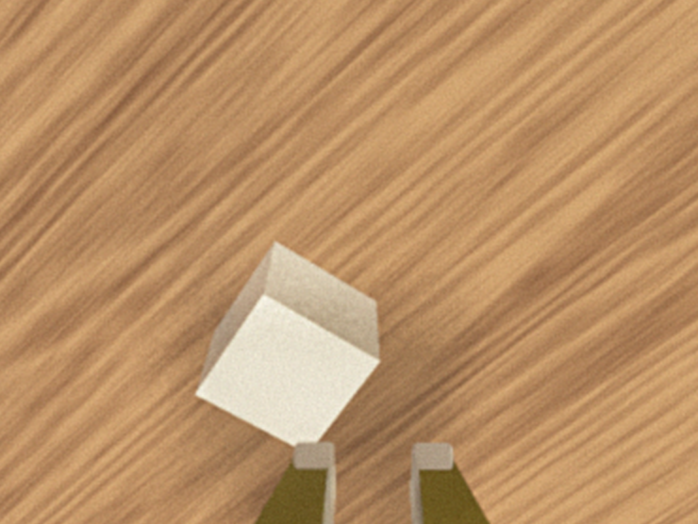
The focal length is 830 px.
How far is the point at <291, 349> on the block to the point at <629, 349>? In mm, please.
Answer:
82 mm.
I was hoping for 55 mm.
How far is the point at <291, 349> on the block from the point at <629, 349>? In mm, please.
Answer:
82 mm.
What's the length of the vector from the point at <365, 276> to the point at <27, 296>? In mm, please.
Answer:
75 mm.
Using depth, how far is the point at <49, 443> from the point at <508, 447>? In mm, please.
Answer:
112 mm.
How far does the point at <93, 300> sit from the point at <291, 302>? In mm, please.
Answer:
53 mm.
